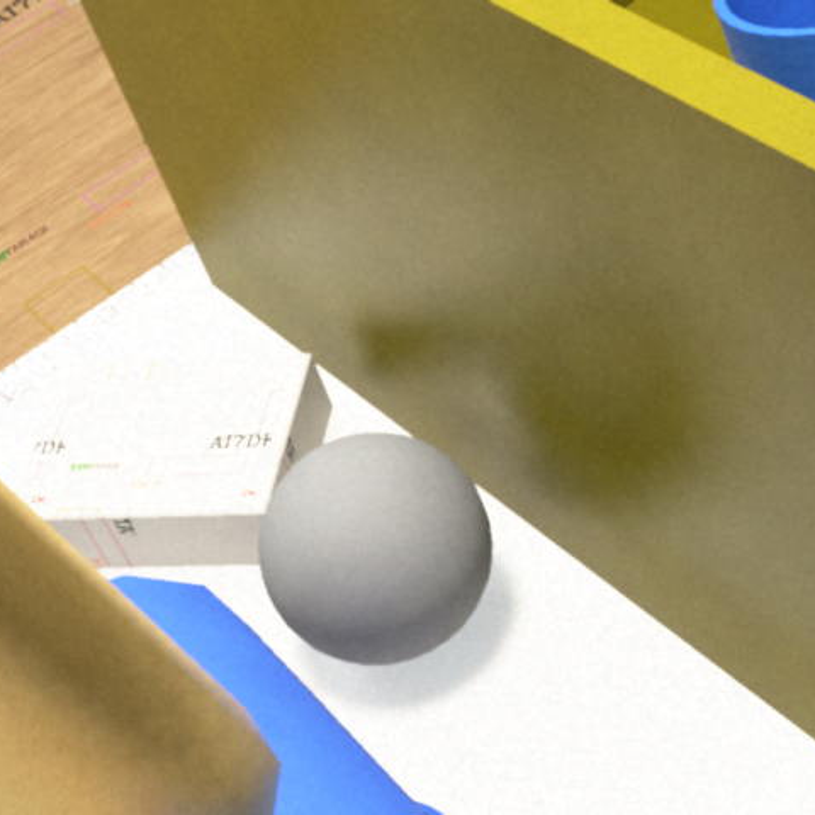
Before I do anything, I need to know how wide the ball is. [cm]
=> Around 6.4 cm
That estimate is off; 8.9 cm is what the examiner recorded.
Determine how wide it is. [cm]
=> 8.9 cm
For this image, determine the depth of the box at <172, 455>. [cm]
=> Around 81.6 cm
